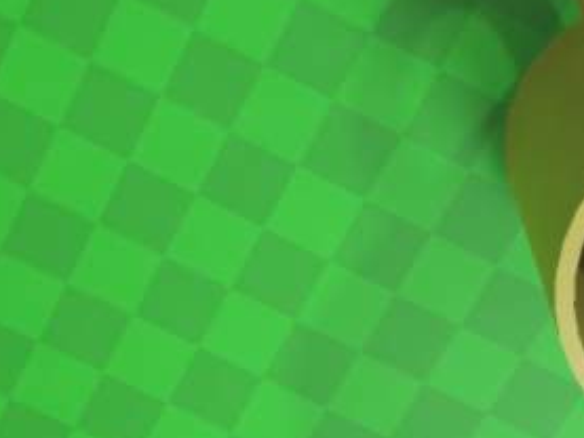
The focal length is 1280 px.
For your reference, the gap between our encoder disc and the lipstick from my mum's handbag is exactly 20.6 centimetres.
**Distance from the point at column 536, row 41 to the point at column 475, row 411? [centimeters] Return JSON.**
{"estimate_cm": 9}

